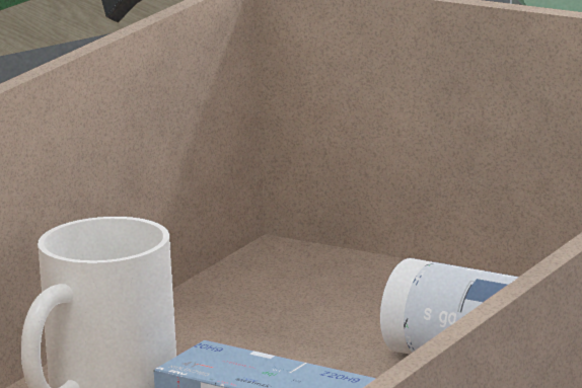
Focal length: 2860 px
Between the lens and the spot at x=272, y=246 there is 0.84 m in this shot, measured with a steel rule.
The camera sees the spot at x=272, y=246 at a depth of 0.84 m.
